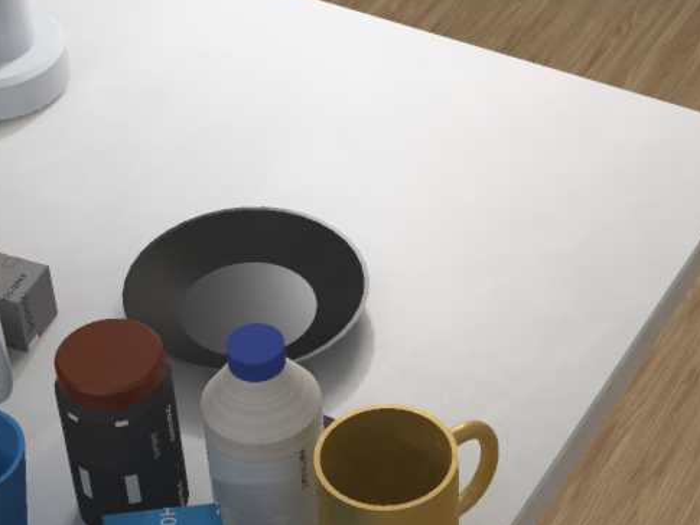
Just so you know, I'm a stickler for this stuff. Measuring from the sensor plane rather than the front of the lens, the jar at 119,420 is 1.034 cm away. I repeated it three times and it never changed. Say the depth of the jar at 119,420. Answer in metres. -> Roughly 1.034 m. The 1.034 cm figure must have the wrong number or unit.
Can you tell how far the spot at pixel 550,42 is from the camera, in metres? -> Depth: 2.514 m.
